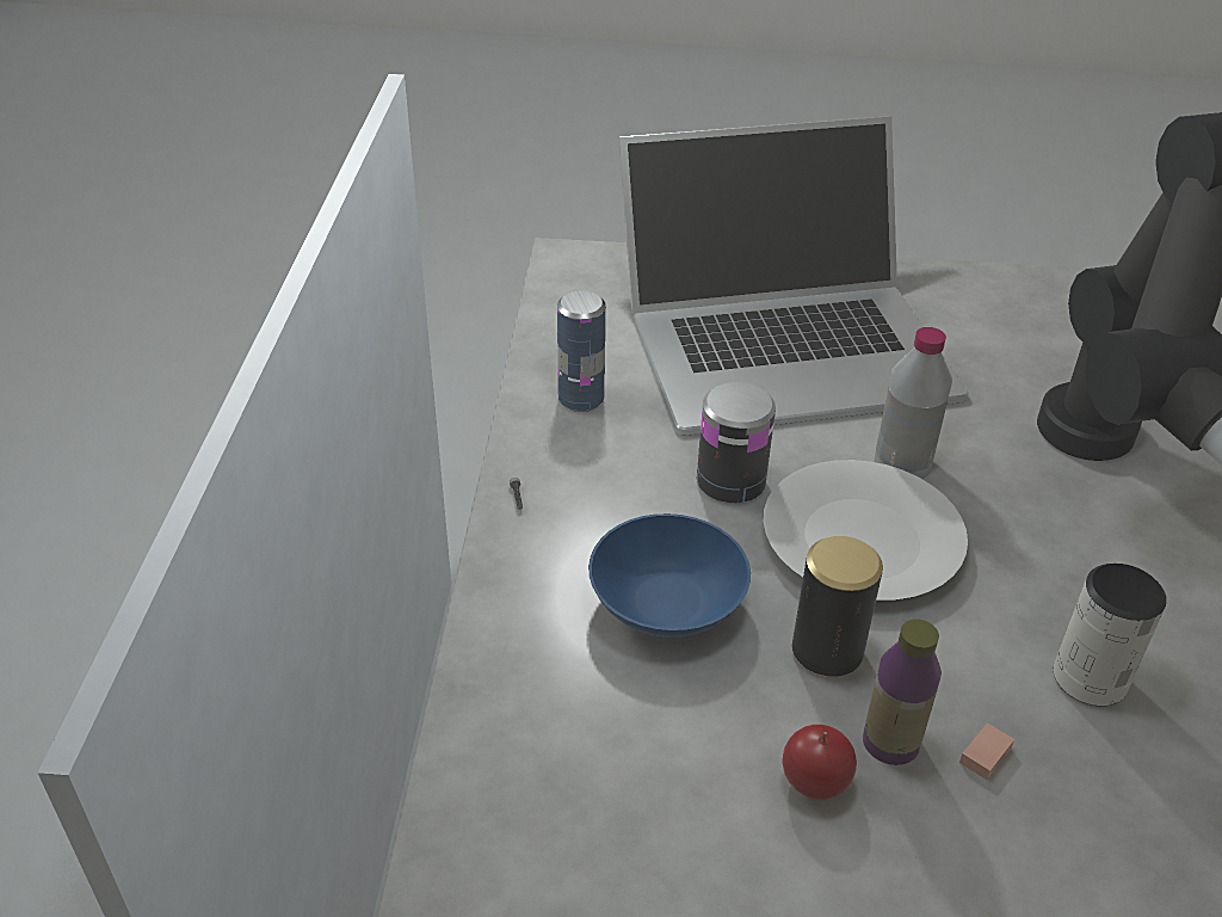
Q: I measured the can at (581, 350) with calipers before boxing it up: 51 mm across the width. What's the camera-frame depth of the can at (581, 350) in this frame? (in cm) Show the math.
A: Actual span = 5.1 cm (given)
Edge pixels: (557, 351), (604, 351)
Apparent span = 604 - 557 = 47 px
Focal length: about 1250 px
Distance from the camera = focal length * actual span / apparent span = 1250 * 5.1 / 47 = 135.6 cm
